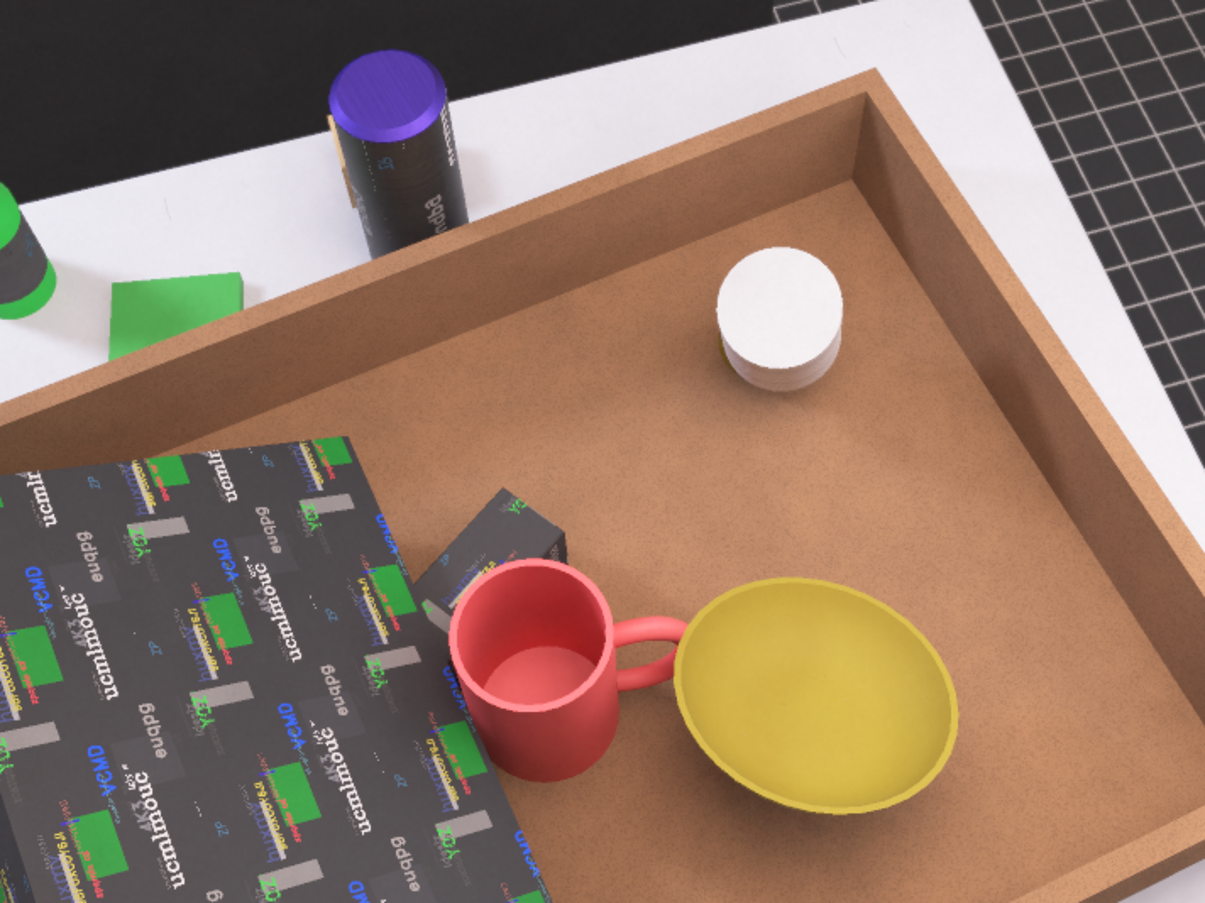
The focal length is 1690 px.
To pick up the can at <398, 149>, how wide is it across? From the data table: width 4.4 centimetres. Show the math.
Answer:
Actual span ≈ 4.4 cm (from the question)
So the width is 4.4 cm.
